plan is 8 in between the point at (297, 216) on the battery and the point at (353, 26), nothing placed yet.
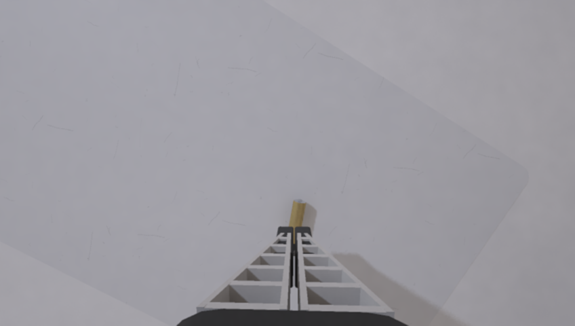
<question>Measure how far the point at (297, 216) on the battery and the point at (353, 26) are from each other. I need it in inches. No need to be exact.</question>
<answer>approximately 6 in</answer>
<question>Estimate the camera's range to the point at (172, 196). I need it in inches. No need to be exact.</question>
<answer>approximately 7 in</answer>
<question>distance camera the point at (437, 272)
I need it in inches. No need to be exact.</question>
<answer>approximately 7 in</answer>
